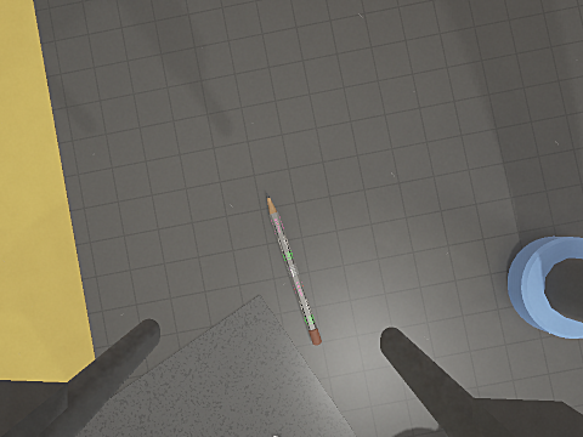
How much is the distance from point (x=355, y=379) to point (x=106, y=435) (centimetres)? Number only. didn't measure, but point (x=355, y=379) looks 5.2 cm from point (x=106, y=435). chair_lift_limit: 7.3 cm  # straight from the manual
24.1
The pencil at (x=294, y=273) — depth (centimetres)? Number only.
32.5
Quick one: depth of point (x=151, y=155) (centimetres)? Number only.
32.9
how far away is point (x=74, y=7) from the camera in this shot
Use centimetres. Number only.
32.9
